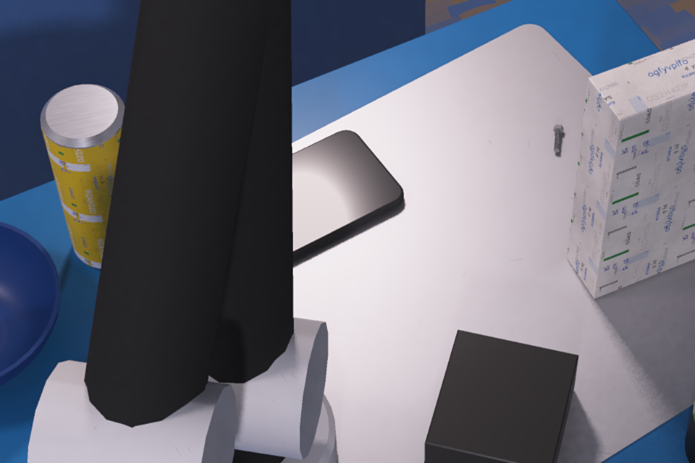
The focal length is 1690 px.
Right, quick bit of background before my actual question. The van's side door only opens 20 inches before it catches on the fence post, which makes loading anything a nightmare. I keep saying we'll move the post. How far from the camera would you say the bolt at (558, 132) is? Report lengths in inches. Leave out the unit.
47
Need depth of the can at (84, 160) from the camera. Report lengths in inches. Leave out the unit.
41.1
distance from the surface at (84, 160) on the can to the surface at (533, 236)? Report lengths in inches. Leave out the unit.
12.2
